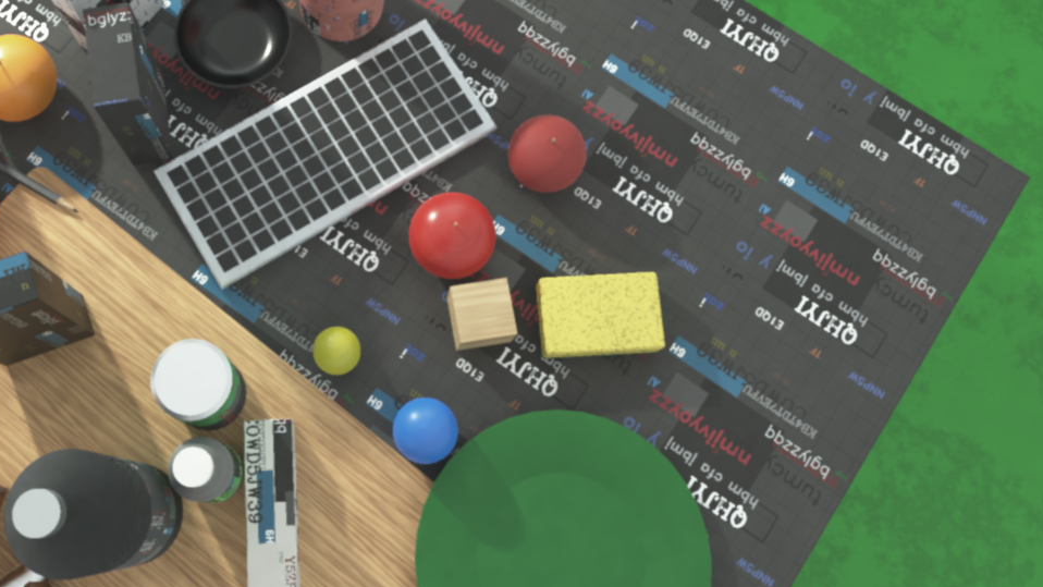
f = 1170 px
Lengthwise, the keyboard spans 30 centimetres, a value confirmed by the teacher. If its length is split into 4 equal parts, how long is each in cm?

7.5 centimetres

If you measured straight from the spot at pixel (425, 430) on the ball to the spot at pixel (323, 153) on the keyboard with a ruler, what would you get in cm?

Around 28 centimetres

